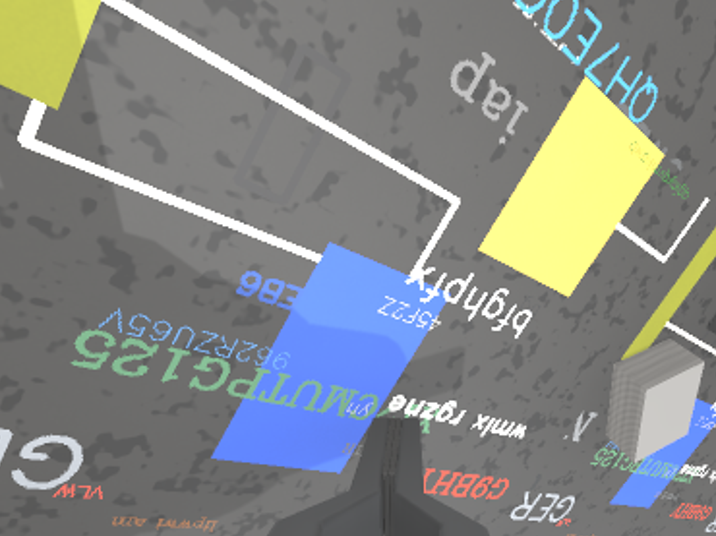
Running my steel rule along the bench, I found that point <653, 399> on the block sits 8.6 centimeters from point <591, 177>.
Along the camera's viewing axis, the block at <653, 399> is 15.5 centimeters out.
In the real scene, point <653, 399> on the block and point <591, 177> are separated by 8.6 centimeters, point to point.
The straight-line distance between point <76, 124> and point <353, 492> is 8.6 centimeters.
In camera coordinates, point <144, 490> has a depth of 12.7 centimeters.
